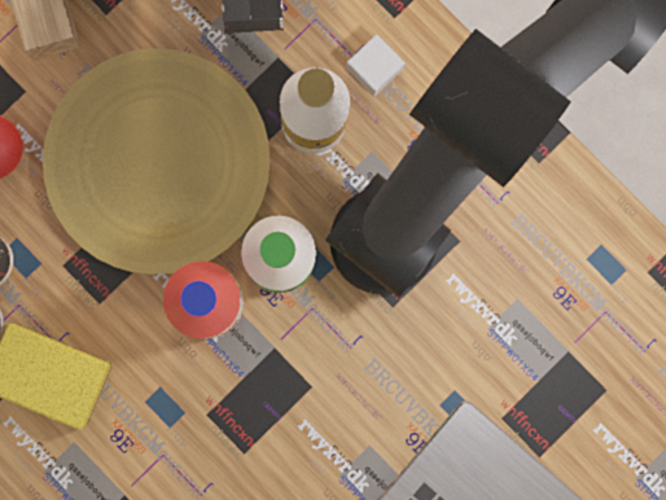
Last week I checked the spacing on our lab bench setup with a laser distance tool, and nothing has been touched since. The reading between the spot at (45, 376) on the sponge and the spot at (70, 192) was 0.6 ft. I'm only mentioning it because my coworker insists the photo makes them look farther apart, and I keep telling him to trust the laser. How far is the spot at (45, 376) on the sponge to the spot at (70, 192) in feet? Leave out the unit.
0.6
